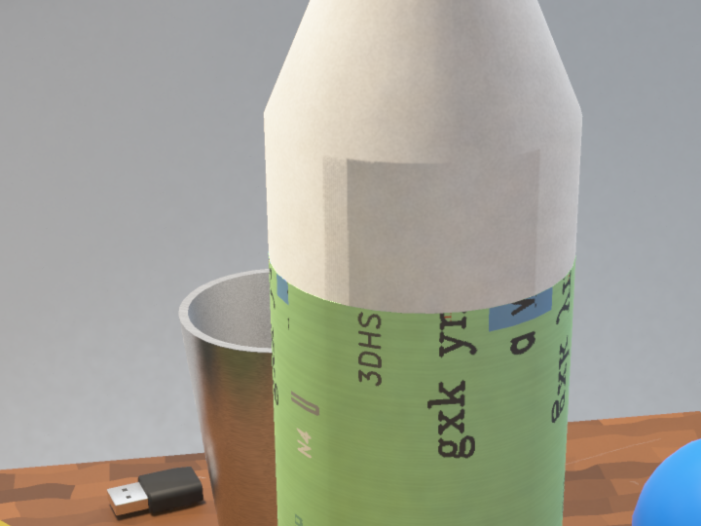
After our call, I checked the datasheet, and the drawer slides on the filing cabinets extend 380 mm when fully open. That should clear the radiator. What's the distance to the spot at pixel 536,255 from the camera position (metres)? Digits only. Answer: 0.35
